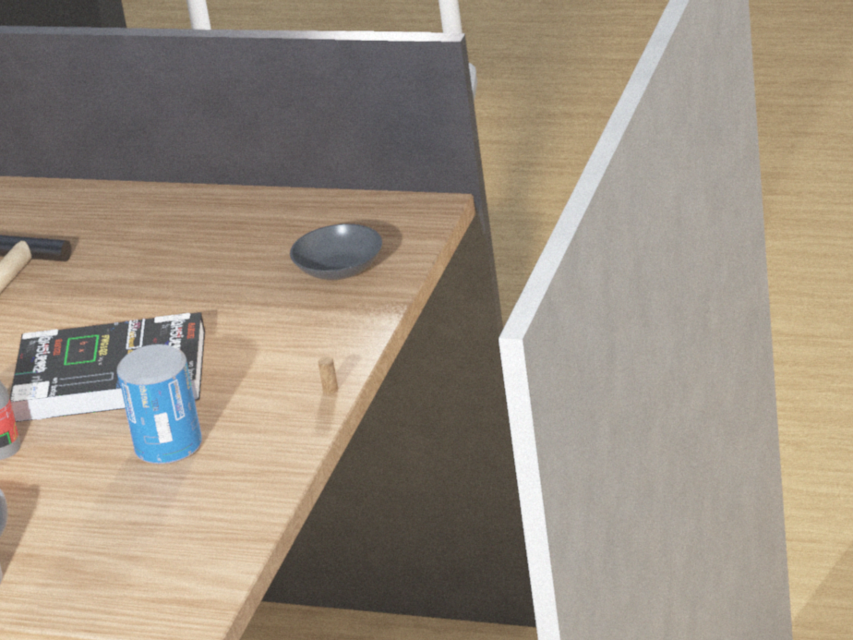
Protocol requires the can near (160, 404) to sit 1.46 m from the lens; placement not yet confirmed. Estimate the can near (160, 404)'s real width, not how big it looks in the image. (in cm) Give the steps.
Distance from the camera: about 286.3 cm
Endpoints: (126, 411), (193, 397)
Apparent span = sqrt((193 - 126)^2 + (411 - 397)^2) = 68 px
Focal length: about 2710 px
Actual span = distance from the camera * apparent span / focal length = 286.3 * 68 / 2710 = 7.2 cm
